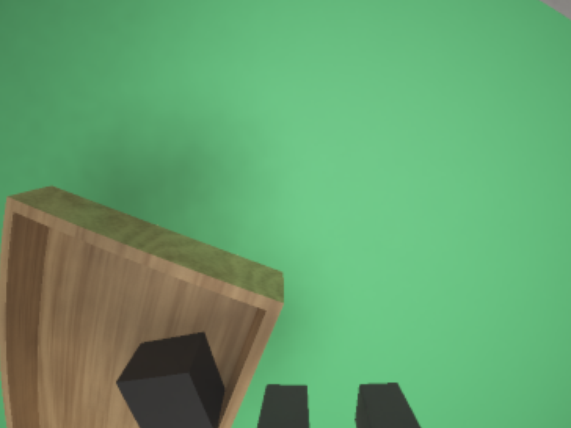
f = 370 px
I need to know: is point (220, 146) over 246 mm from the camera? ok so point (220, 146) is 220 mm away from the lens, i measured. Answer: No
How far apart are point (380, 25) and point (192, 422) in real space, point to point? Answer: I get 274 mm.
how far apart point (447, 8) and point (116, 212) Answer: I get 256 mm.
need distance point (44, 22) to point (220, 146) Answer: Straight line: 167 mm.
